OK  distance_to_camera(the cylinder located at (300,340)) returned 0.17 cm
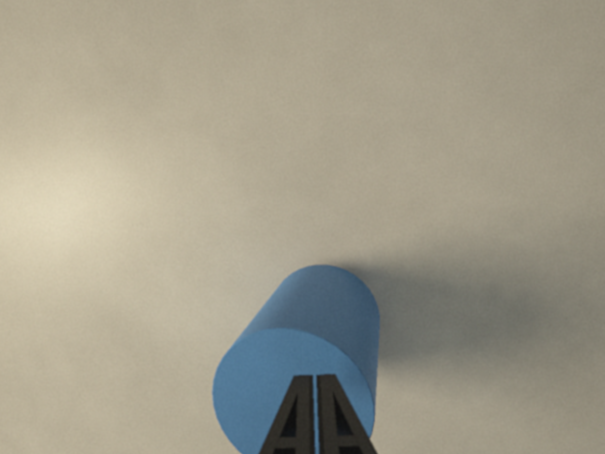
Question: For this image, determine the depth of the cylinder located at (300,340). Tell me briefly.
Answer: 0.17 cm can't be right. It looks like about 12.4 cm.

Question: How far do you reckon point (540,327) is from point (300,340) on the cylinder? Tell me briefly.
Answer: Approximately 11.7 cm.

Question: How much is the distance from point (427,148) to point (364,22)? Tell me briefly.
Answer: 5.8 cm or so.

